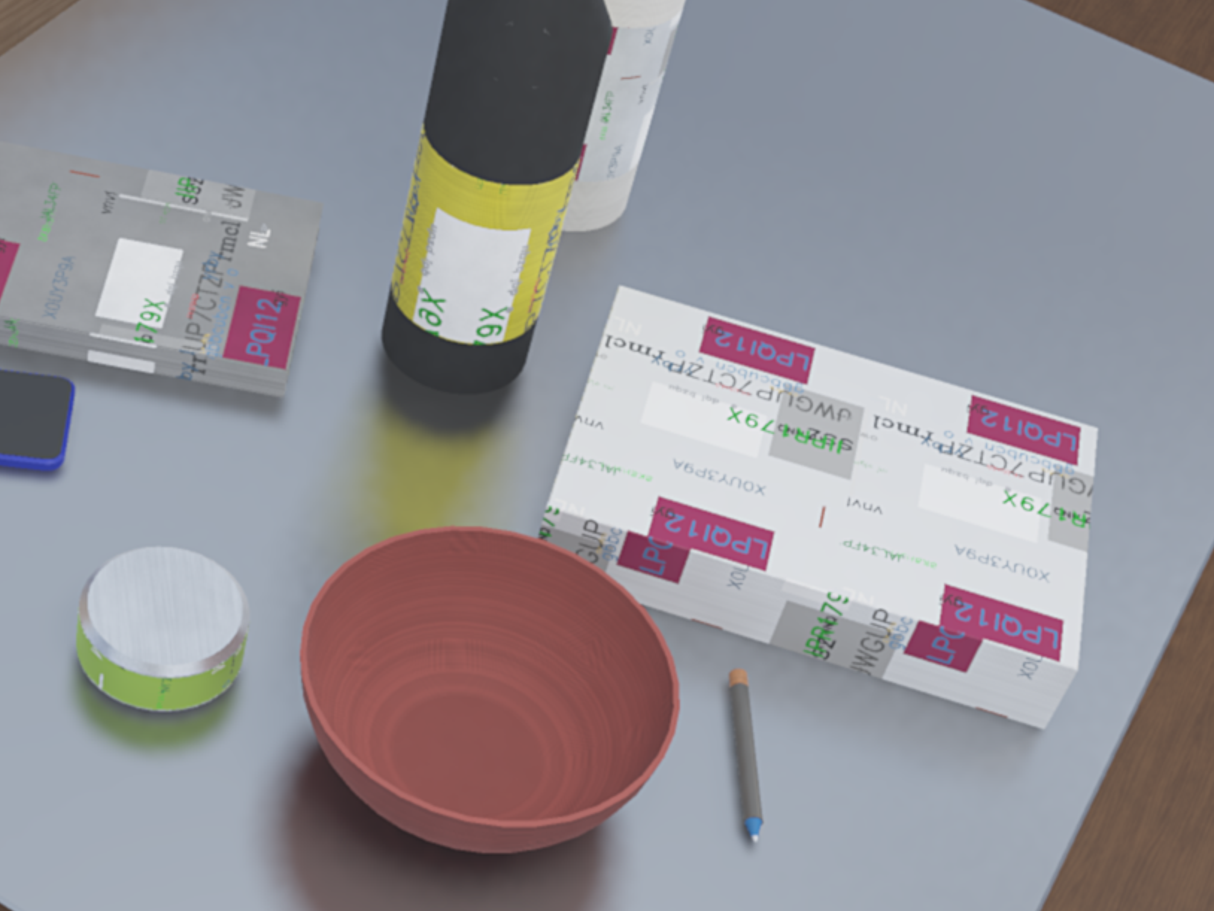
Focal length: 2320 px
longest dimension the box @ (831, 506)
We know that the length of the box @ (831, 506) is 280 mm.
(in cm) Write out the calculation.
Real span = 28.0 cm (from the question)
So the length is 28.0 cm.
